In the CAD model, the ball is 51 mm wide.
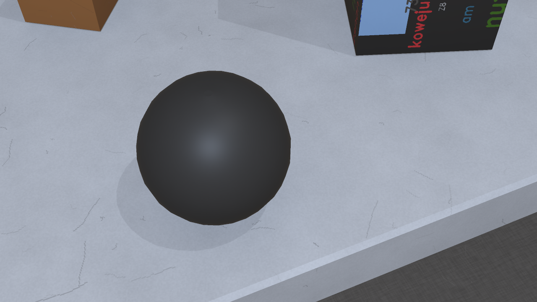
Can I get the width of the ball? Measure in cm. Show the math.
Real span: about 5.1 cm, as given
There's nothing to calculate: the width is 5.1 cm.
